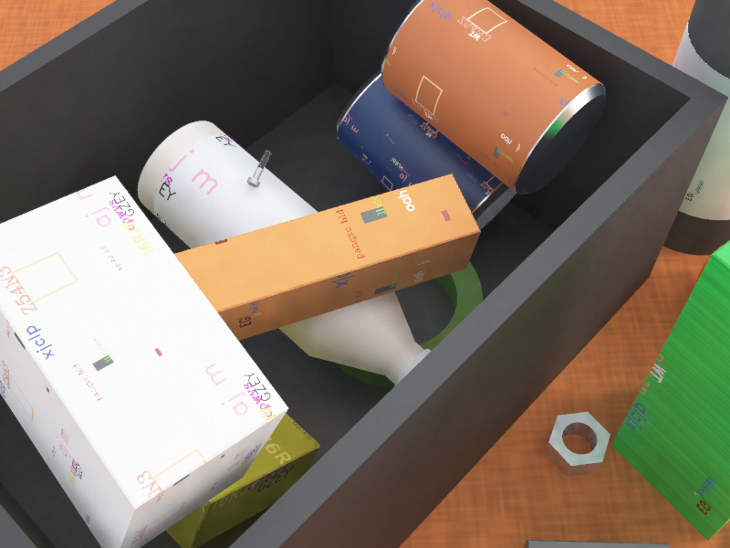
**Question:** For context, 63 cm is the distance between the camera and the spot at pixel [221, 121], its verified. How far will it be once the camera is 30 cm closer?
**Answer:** 33 cm.

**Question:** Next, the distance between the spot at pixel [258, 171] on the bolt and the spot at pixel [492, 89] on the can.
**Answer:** 14.2 cm.

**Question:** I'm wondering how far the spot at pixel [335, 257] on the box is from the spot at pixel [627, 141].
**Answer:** 19.2 cm.

